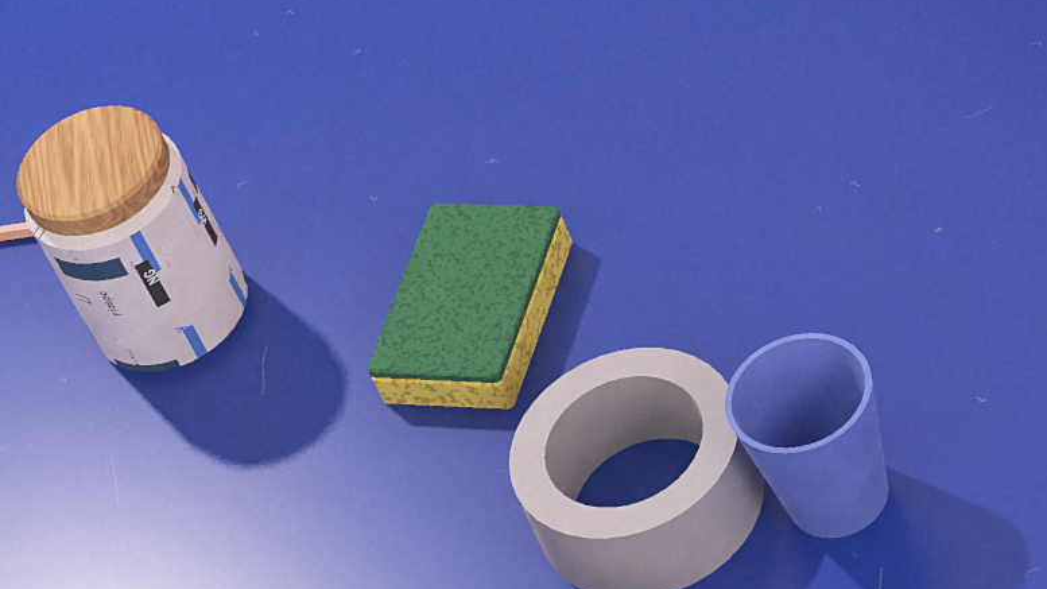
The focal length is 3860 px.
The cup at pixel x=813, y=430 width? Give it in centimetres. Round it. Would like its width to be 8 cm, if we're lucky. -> 6 cm.
